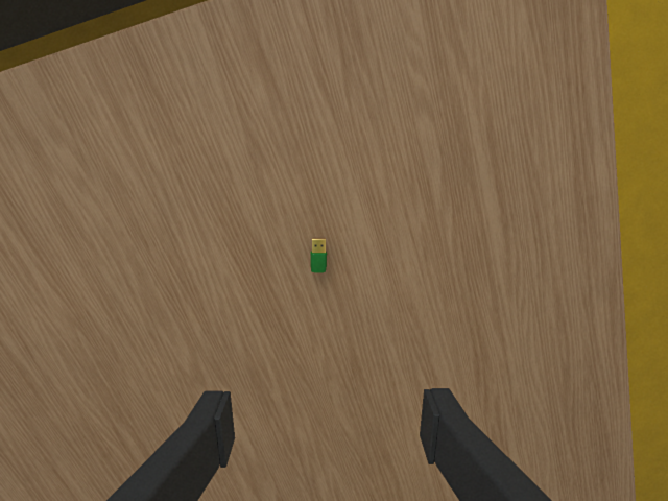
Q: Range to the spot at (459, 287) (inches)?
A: 13.4 in
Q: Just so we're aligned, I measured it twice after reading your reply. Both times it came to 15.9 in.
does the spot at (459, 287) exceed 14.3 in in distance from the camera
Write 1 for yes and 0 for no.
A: 1
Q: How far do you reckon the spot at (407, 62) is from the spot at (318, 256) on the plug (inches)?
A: 8 in
